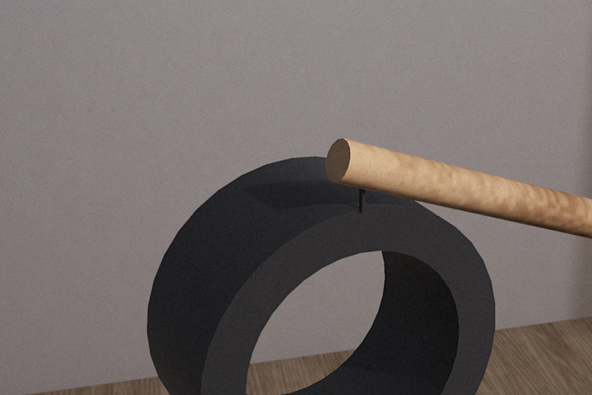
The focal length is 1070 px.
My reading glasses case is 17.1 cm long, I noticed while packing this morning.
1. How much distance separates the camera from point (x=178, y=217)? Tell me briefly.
In camera coordinates, point (x=178, y=217) has a depth of 259.6 cm.
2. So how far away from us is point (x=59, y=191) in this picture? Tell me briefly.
The camera is separated from point (x=59, y=191) by 250.5 cm.
